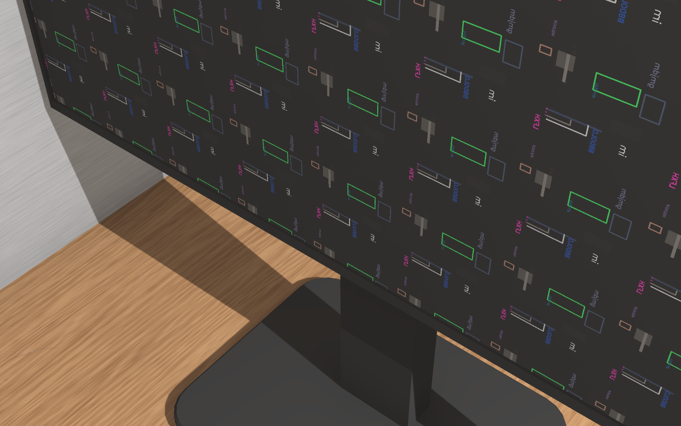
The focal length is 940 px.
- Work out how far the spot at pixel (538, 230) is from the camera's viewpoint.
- approximately 42 cm
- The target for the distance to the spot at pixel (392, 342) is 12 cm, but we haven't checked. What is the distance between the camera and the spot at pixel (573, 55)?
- approximately 35 cm
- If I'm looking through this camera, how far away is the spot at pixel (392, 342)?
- approximately 56 cm
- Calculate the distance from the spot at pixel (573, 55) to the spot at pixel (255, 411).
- approximately 35 cm
